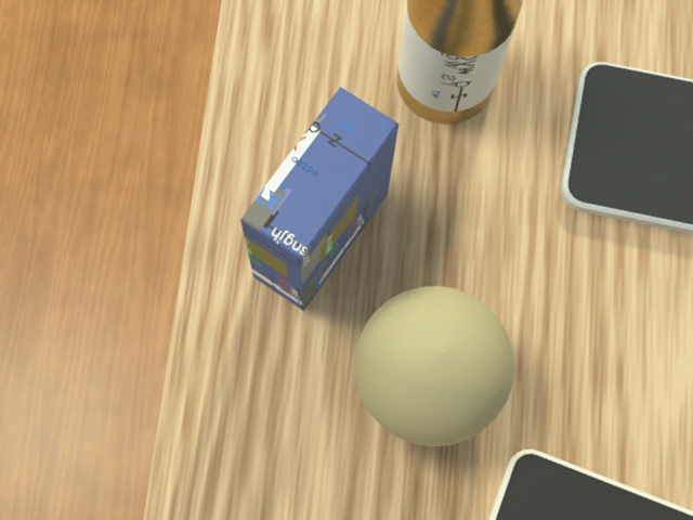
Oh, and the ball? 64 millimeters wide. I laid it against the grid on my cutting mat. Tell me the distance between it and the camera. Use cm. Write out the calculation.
True span = 6.4 cm (as stated)
Opposite edges: (378, 310), (490, 422)
Span in the image = √((490 − 378)² + (422 − 310)²) = 158 px
Focal length ≈ 1120 px
Distance = focal length × true span / span in the image = 1120 × 6.4 / 158 = 45.4 cm
